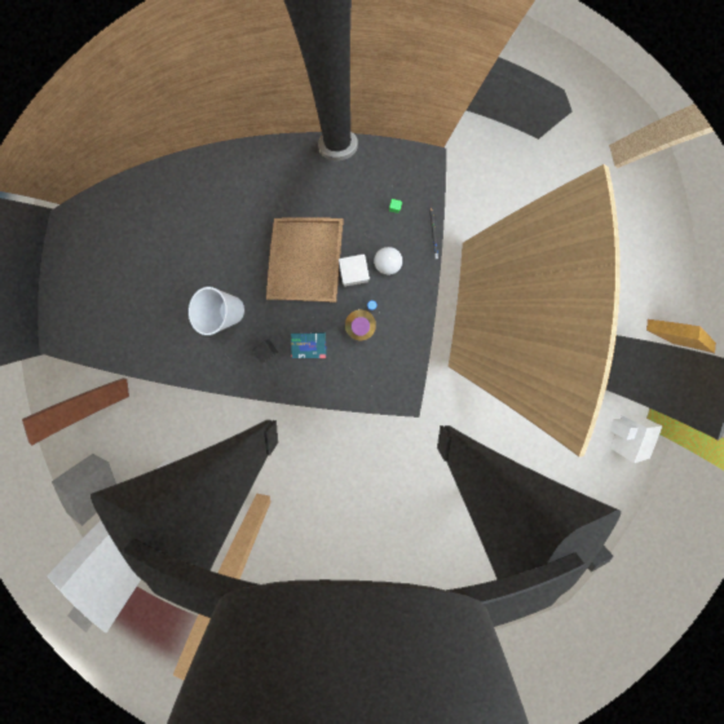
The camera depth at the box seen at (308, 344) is 527 millimeters.
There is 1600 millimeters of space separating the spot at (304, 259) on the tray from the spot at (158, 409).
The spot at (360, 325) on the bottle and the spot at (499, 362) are 634 millimeters apart.
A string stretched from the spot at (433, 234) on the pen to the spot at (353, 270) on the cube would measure 195 millimeters.
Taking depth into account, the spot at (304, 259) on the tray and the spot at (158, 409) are 1600 millimeters apart.
